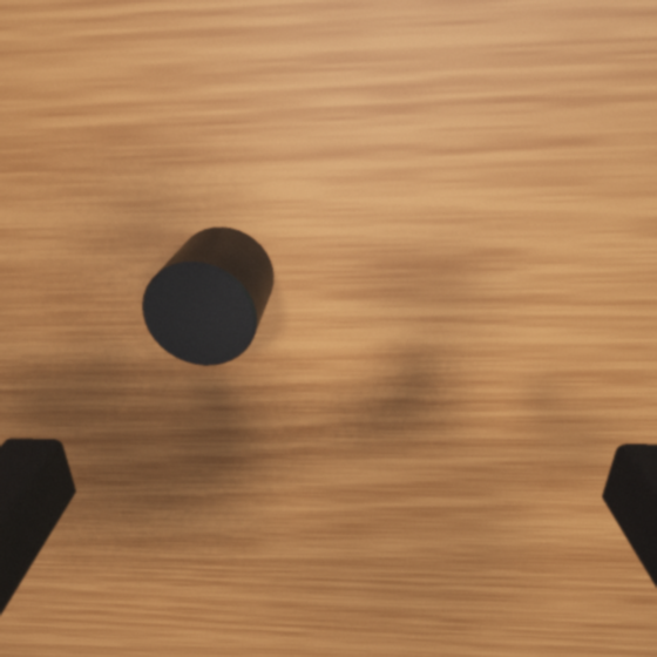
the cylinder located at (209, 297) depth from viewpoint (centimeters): 15
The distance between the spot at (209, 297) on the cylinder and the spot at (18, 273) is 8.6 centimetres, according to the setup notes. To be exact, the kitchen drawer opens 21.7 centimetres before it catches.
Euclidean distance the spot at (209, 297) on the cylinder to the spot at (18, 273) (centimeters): 8.6
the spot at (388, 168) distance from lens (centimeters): 16.3
